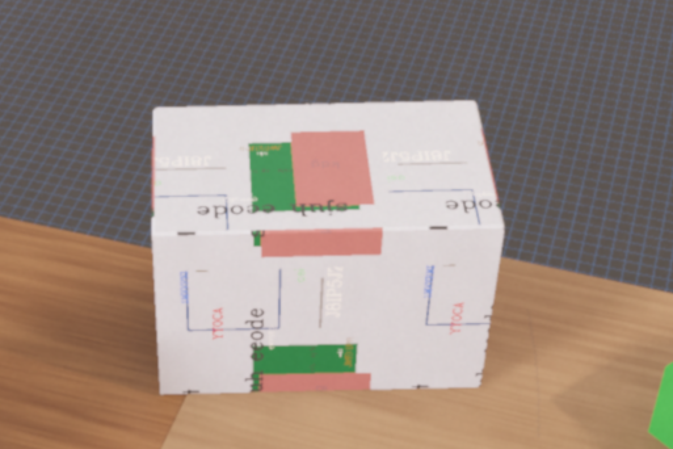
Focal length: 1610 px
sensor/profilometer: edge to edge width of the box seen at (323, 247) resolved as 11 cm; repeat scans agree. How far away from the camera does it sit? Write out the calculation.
Physical size ≈ 11.0 cm, as given
Edges: (154, 251), (501, 243)
Size in the image = √((501 - 154)² + (251 - 243)²) = 347 px
Depth = focal length · physical size / size in the image = 1610 · 11.0 / 347 = 51.0 cm
